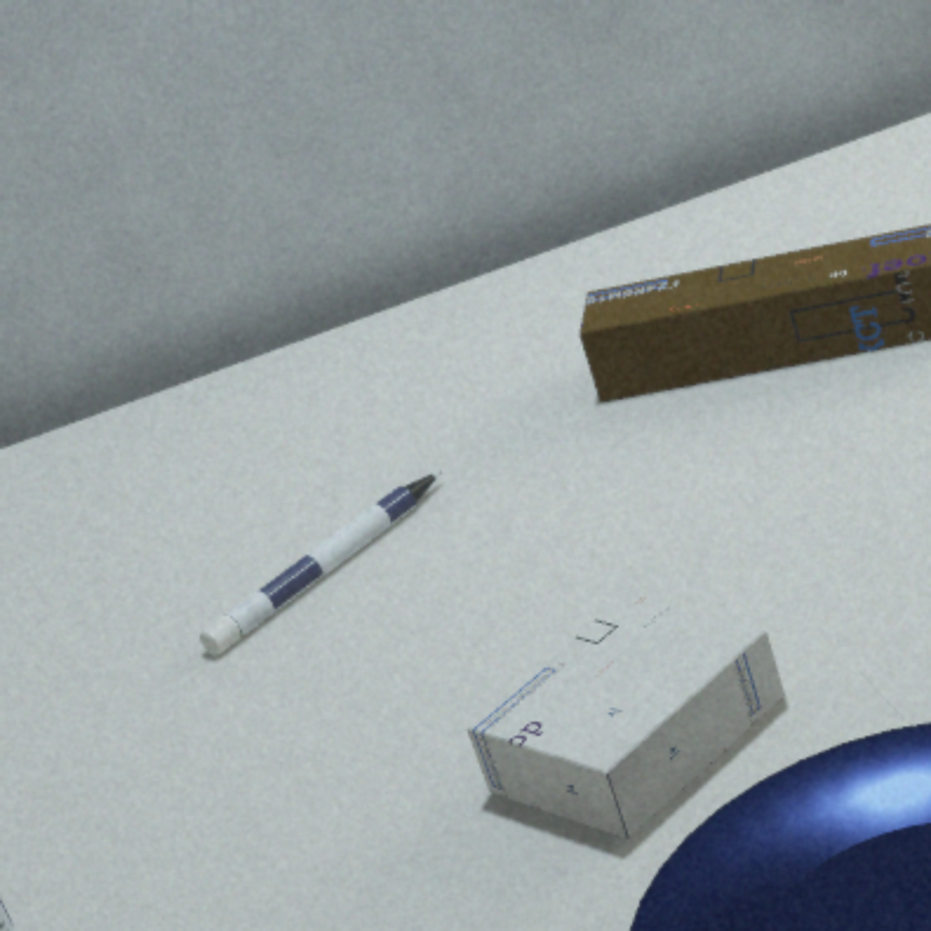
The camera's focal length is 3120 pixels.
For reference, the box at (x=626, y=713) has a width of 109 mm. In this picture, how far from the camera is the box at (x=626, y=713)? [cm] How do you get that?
Real span = 10.9 cm (given)
Edges: (524, 802), (736, 623)
Span in pixels = sqrt((736 - 524)^2 + (802 - 623)^2) = 277 px
Depth = focal length * real span / span in pixels = 3120 * 10.9 / 277 = 122.8 cm
